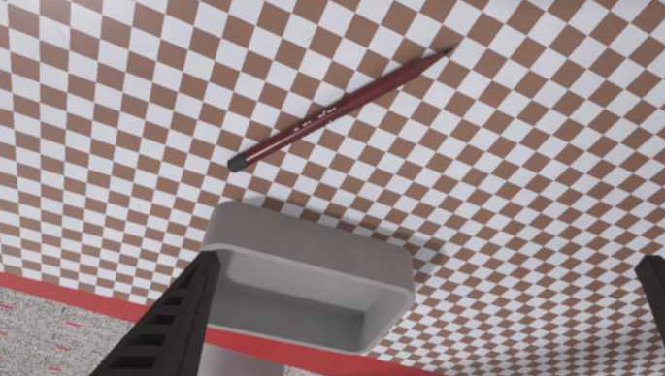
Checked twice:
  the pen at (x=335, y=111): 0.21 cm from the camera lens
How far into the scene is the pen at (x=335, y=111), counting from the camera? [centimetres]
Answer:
0.21 cm can't be right. It looks like about 20.1 cm.
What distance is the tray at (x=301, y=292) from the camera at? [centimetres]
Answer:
31 cm.
